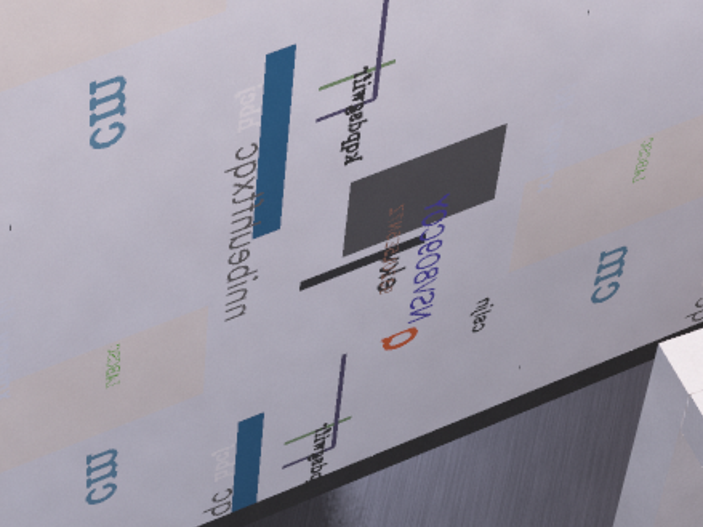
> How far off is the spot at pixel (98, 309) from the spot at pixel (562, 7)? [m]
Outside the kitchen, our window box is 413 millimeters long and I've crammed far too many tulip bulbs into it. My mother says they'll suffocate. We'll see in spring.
0.132
